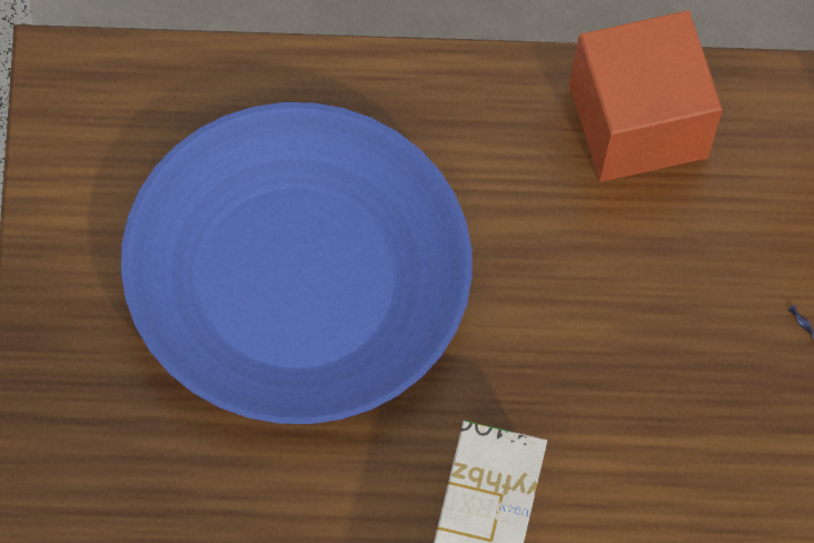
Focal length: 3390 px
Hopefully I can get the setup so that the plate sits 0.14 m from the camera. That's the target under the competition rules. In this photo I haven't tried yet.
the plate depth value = 1.59 m
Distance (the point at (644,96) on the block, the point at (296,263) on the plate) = 0.18 m
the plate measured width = 0.16 m
